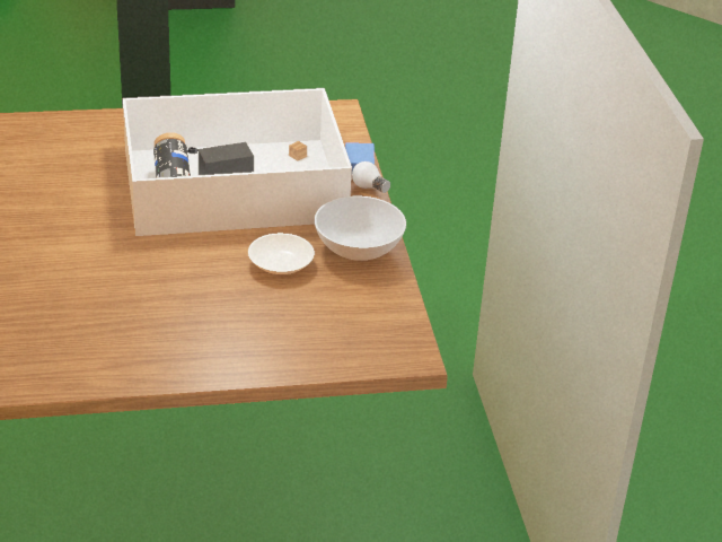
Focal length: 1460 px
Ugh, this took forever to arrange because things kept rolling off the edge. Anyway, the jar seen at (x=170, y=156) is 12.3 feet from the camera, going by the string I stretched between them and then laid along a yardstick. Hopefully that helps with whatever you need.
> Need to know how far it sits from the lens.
12.3 feet
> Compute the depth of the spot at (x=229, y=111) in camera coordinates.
Roughly 12.9 feet
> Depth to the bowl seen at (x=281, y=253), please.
Roughly 11.8 feet
